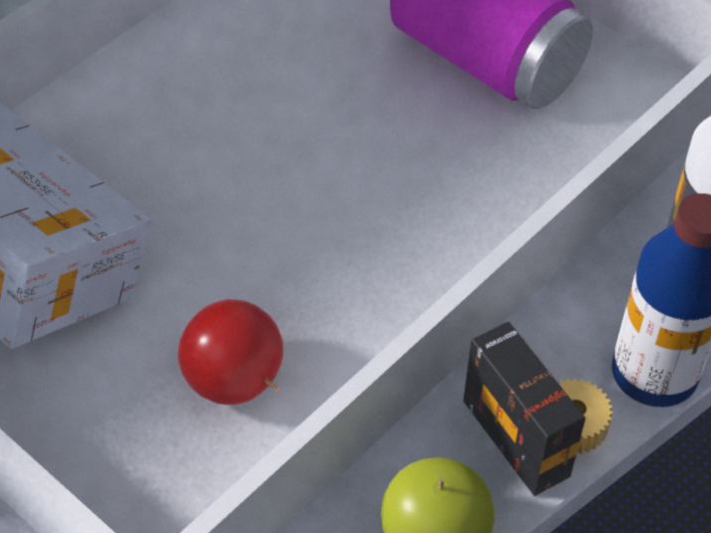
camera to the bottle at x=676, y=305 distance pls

~0.873 meters

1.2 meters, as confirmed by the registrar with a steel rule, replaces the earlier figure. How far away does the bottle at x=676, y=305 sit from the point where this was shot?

1.2 meters

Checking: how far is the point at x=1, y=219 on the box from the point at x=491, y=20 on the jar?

~0.519 meters

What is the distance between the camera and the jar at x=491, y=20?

~1.466 meters

